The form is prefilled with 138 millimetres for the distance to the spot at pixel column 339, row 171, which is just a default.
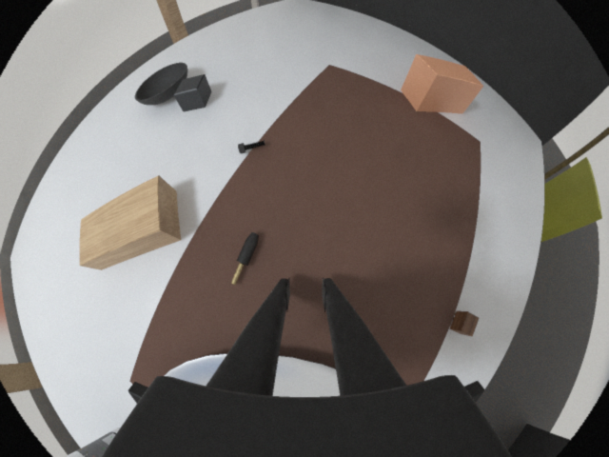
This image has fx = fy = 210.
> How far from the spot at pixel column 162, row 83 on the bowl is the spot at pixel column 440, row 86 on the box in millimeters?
About 393 millimetres
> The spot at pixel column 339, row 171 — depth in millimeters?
About 188 millimetres
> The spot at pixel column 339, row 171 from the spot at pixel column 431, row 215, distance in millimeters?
About 99 millimetres
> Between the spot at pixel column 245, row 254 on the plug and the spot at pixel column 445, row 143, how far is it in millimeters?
About 256 millimetres
